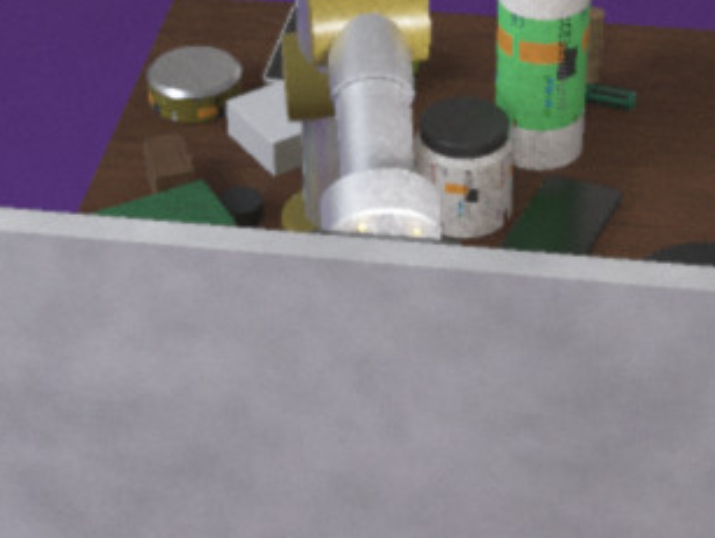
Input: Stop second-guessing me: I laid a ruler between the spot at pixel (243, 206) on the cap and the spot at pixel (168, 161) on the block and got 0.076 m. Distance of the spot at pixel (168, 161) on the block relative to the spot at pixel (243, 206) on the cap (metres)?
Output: 0.076 m
